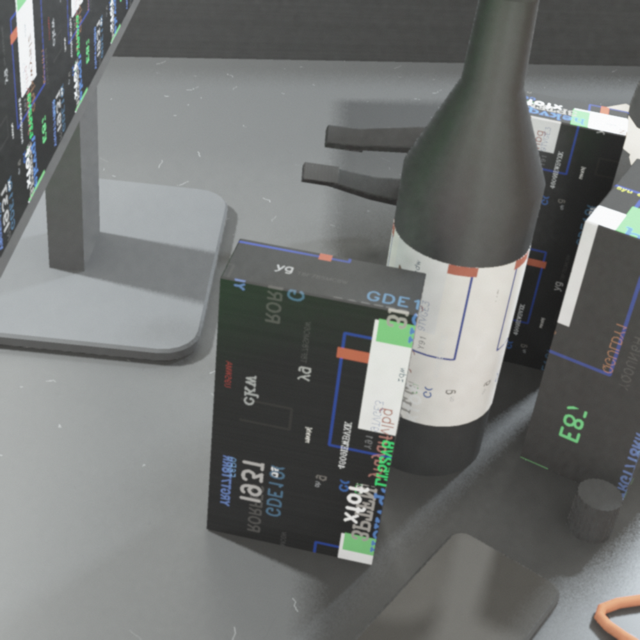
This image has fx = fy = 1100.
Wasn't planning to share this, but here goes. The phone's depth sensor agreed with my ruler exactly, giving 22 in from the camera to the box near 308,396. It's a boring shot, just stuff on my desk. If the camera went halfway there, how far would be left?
11 in
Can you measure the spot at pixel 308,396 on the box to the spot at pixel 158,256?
12.3 in
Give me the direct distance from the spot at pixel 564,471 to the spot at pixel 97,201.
15.6 in
